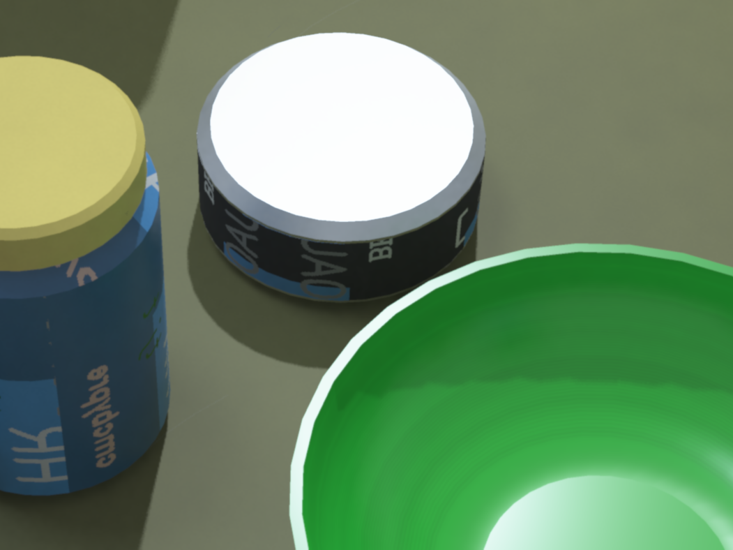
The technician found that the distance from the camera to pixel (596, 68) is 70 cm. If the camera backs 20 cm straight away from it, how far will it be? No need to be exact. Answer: 90 cm
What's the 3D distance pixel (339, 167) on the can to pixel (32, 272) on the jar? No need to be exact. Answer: about 13 cm
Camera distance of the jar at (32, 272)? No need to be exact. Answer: about 51 cm
